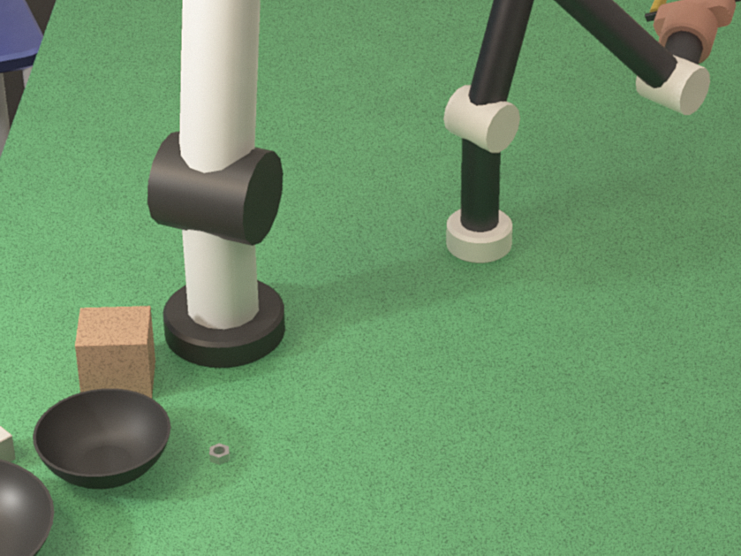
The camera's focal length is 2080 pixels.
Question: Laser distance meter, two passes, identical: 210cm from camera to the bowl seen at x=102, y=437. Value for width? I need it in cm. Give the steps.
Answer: Distance ≈ 210.0 cm (given)
Edge pixels: (38, 454), (170, 421)
Size in the image = sqrt((170 - 38)^2 + (454 - 421)^2) = 136 px
True size = distance * size in the image / focal length = 210.0 * 136 / 2080 = 13.7 cm
